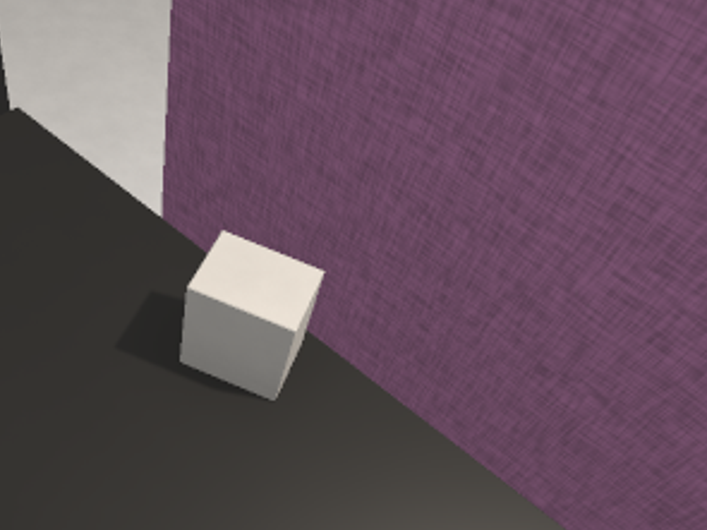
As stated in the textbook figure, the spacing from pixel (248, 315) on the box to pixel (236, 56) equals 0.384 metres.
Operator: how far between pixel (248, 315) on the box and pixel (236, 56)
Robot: Using the given value, 0.384 metres.
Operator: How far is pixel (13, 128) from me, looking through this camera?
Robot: That's 0.649 metres.
